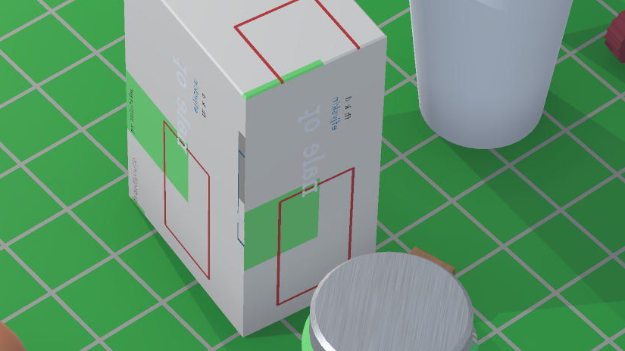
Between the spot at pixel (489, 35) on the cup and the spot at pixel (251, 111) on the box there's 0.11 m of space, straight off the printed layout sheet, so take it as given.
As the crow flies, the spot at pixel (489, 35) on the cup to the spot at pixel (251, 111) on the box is 0.11 m.
